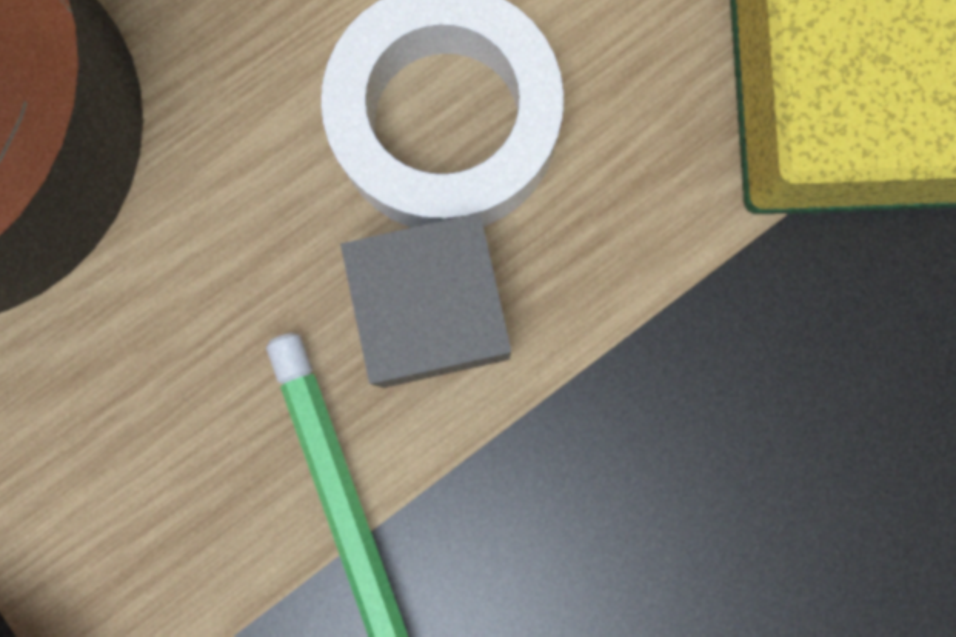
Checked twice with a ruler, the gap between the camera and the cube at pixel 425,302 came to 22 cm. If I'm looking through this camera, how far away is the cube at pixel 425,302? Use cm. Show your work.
Depth = 22.0 cm (given)
So the depth is 22.0 cm.
